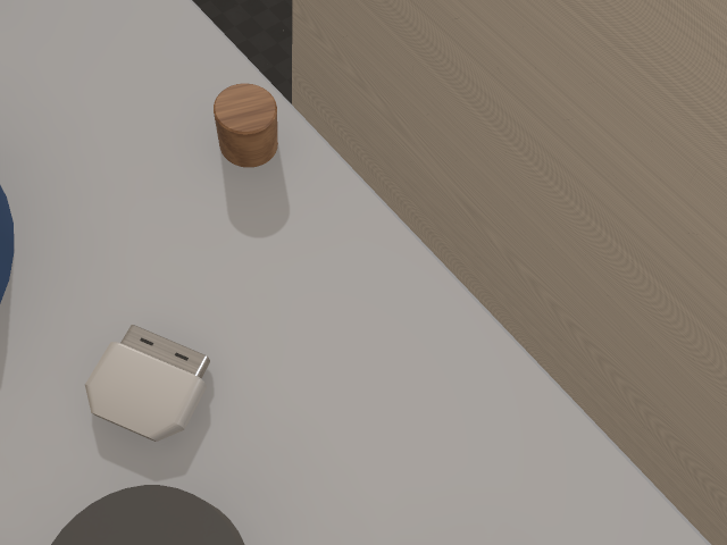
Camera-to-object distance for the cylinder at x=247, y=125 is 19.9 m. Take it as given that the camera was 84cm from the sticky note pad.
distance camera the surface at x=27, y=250 about 19.5cm
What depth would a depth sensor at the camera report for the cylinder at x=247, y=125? I think there's been a mix-up: it looks like 19.9cm, not 19.9 m.
